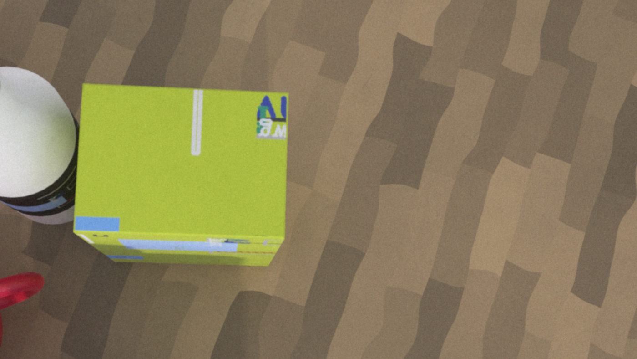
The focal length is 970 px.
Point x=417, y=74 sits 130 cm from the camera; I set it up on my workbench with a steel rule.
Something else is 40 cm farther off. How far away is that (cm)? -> 170
